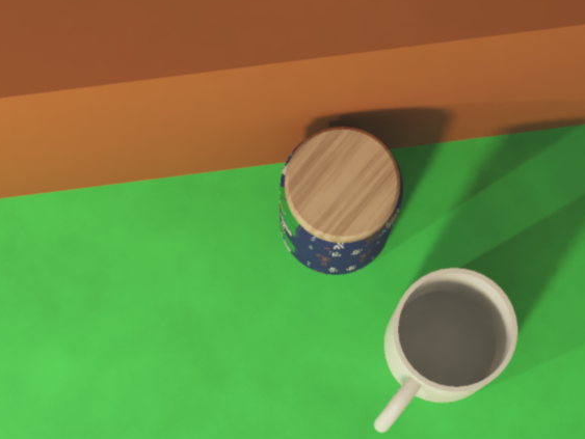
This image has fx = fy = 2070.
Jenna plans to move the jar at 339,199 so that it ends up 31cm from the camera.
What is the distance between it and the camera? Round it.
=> It's roughly 123cm from the lens.
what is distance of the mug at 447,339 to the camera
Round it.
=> That's 137cm.
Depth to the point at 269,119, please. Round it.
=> 124cm or so.
